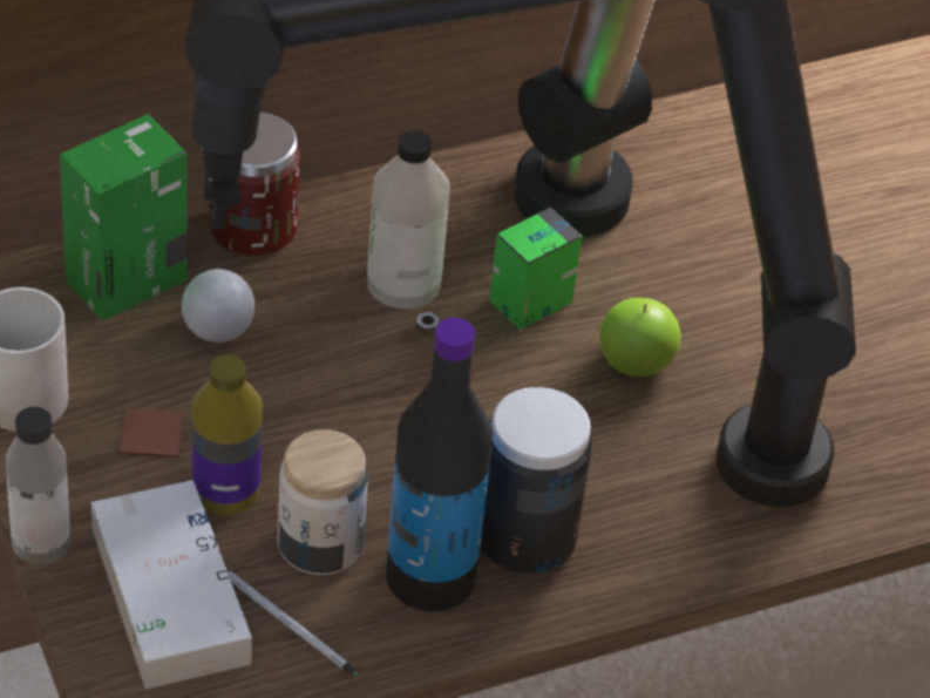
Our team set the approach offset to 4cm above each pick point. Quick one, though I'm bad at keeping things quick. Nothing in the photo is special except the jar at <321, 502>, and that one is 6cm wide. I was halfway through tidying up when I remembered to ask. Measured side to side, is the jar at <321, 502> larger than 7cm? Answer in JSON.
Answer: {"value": false}
